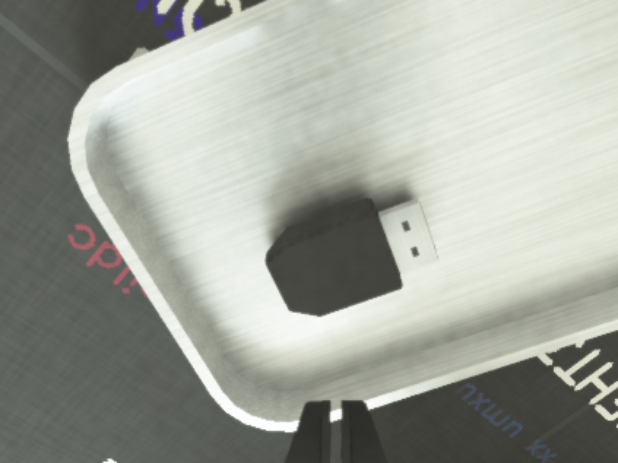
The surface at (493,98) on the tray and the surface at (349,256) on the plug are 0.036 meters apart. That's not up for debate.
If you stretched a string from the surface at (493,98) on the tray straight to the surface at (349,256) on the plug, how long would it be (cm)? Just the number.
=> 3.6
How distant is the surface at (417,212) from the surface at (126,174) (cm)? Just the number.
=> 5.1
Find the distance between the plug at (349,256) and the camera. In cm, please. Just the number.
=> 9.5
